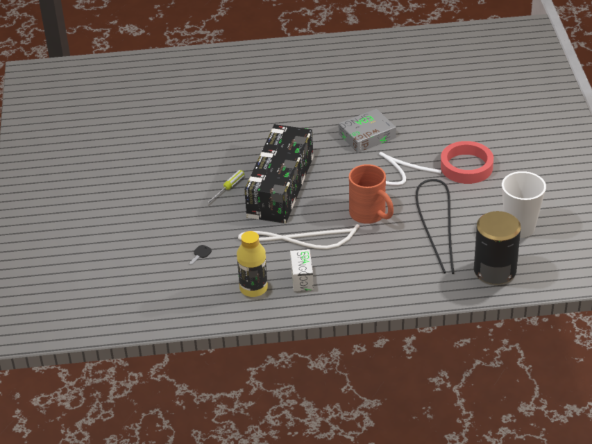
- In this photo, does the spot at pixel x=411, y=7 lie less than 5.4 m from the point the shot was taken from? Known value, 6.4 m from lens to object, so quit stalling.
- nope
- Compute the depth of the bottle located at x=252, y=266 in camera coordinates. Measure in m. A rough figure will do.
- approx. 3.3 m
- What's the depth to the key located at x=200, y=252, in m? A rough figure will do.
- approx. 3.5 m
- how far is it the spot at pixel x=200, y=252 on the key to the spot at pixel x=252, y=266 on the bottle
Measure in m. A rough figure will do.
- approx. 0.2 m
